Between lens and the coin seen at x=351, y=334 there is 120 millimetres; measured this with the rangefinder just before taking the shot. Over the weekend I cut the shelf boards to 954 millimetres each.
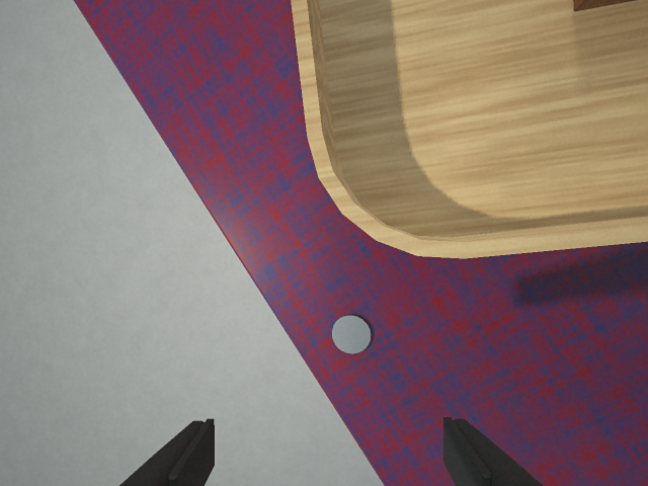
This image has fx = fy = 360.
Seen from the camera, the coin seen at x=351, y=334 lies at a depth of 120 millimetres.
